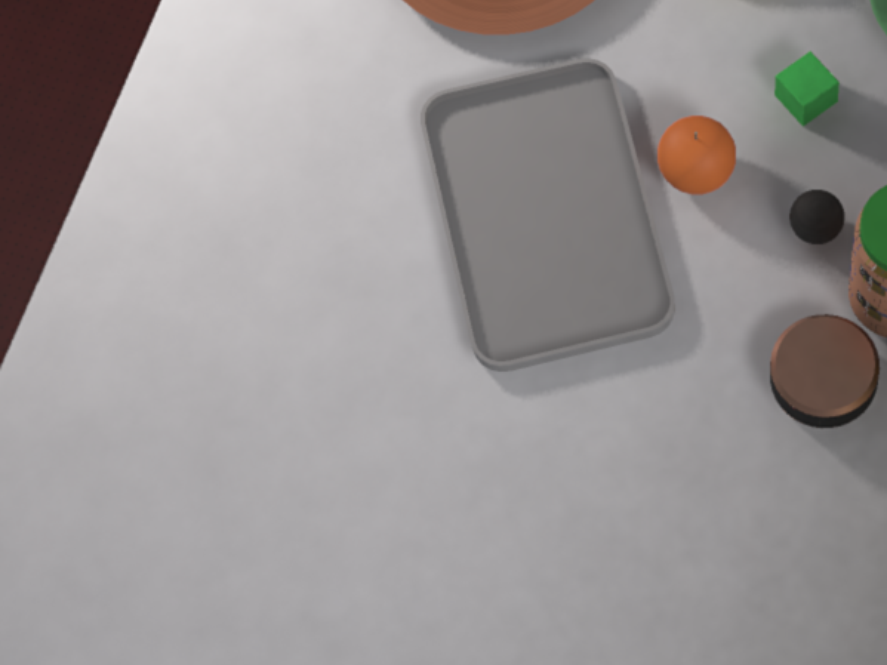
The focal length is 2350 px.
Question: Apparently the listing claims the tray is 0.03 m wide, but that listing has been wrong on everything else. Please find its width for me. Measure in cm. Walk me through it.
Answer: Distance from the camera: about 190.5 cm
Endpoints: (448, 237), (644, 190)
Apparent size = sqrt((644 - 448)^2 + (237 - 190)^2) = 202 px
True size = distance from the camera * apparent size / focal length = 190.5 * 202 / 2350 = 16.4 cm
